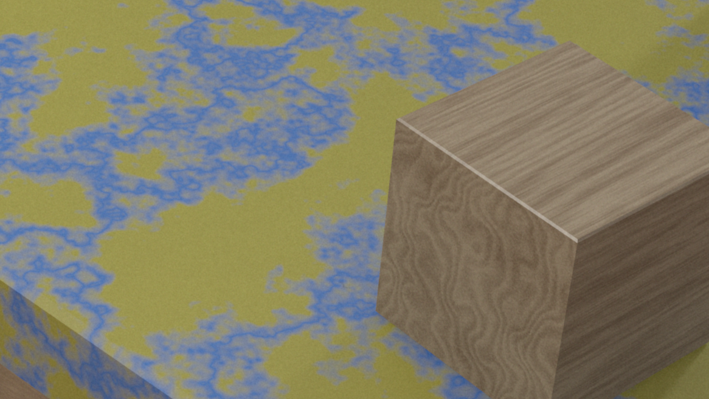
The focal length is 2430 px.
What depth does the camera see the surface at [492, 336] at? It's about 54.1 cm away.
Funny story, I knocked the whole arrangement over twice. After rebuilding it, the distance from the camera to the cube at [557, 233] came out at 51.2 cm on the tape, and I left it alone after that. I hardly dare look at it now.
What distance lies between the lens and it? 51.2 cm.
